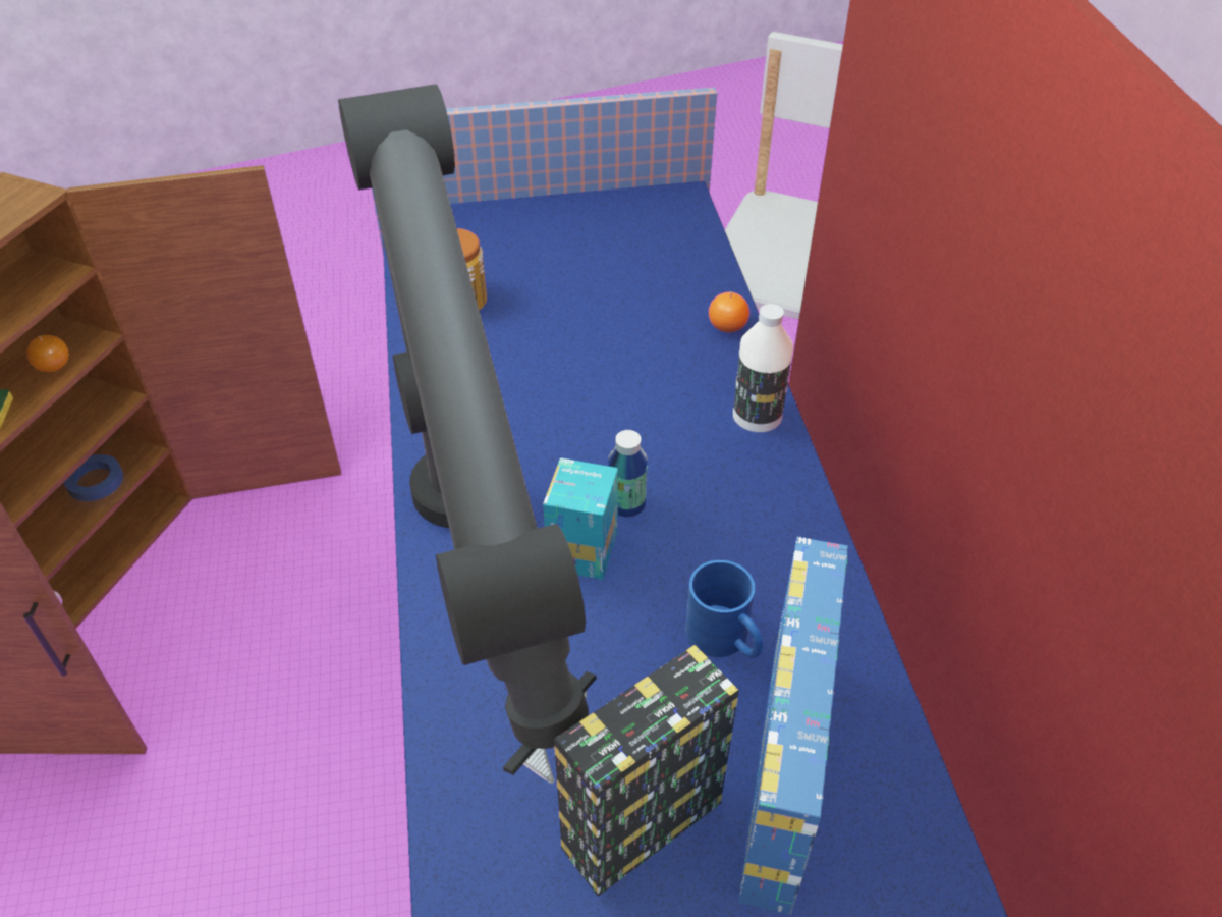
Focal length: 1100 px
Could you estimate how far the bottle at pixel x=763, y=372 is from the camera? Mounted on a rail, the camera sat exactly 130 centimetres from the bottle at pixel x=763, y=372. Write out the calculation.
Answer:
Distance: about 130.0 cm (as stated)
Answer: 130.0 cm
